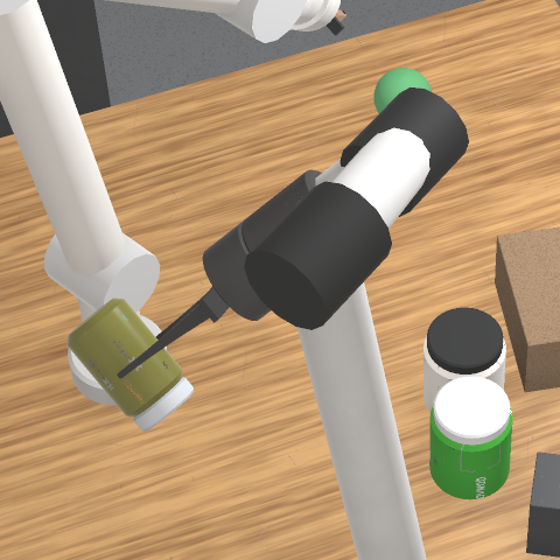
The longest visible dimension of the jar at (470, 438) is 0.12 m.
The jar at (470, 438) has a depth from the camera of 2.02 m.
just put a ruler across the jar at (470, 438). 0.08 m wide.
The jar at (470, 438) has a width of 0.08 m.
